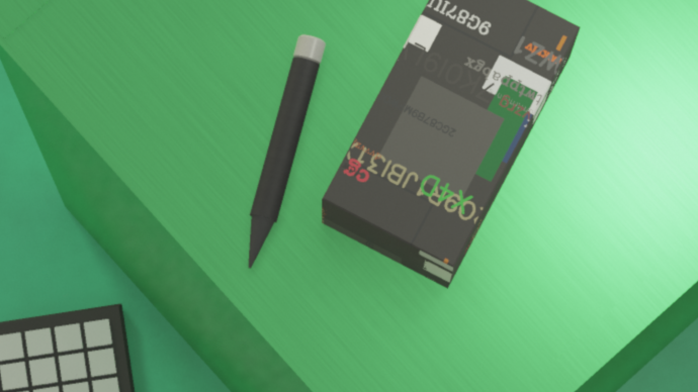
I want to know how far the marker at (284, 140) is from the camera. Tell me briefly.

The z-distance from the camera to the marker at (284, 140) is 1.72 m.

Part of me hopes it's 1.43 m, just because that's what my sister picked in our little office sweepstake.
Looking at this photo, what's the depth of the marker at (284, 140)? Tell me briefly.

In camera coordinates, the marker at (284, 140) has a depth of 1.72 m.

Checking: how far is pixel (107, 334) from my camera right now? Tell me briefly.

Pixel (107, 334) has a depth from the camera of 2.25 m.

